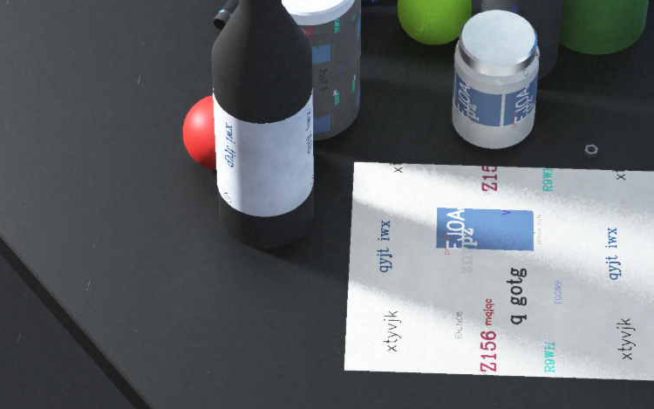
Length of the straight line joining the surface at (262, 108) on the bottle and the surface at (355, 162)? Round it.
Estimated: 0.2 m.

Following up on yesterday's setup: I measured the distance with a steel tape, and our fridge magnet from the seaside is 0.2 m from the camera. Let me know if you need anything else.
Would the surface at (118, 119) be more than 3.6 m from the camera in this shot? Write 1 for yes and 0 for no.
0

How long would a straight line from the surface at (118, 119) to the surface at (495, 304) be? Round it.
Around 0.4 m, point to point.

